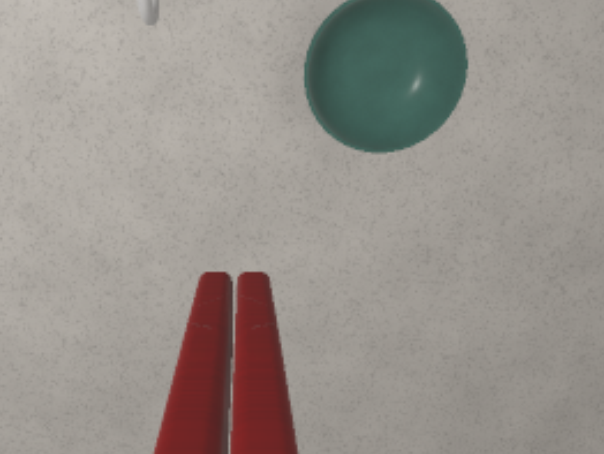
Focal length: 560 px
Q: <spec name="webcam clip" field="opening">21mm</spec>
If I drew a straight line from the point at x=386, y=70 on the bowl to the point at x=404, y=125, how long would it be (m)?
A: Approximately 0.05 m.
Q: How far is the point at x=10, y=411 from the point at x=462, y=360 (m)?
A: Just about 0.464 m.
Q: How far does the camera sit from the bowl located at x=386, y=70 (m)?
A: Looks like 0.477 m.
